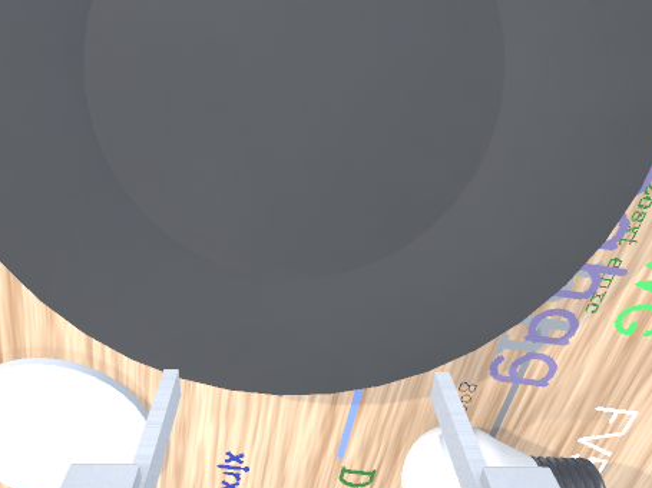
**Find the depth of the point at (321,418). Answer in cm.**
That's 23.6 centimetres.

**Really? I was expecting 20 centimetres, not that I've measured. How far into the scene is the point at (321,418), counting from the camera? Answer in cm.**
Approximately 23.6 centimetres.

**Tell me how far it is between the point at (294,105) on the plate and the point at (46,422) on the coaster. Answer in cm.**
Roughly 18.1 centimetres in a straight line.

